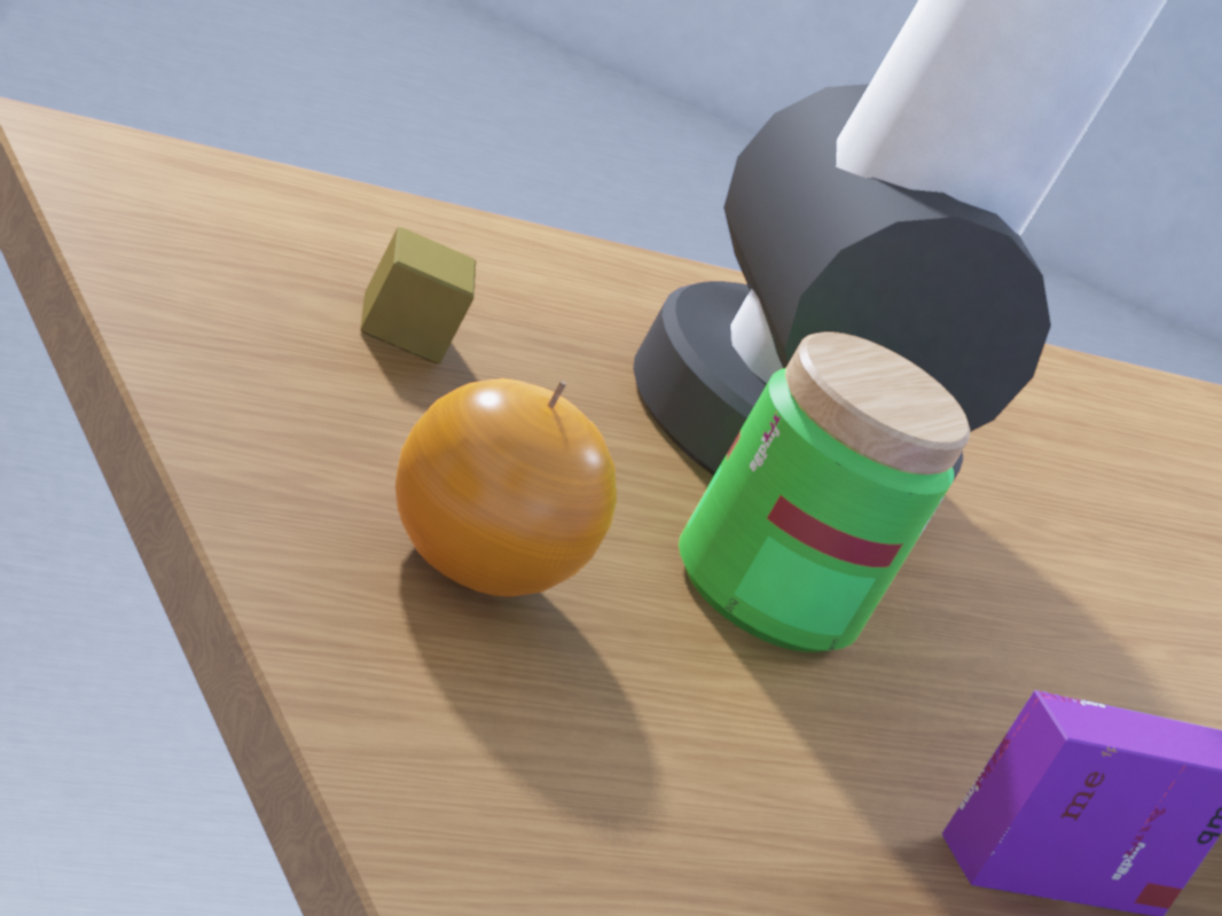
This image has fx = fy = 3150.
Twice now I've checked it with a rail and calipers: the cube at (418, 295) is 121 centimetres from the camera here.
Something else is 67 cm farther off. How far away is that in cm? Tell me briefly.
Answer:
Going by the figure you gave, it's 188 cm.
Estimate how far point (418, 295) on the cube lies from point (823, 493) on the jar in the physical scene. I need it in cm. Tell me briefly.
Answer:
I get 18.8 cm.
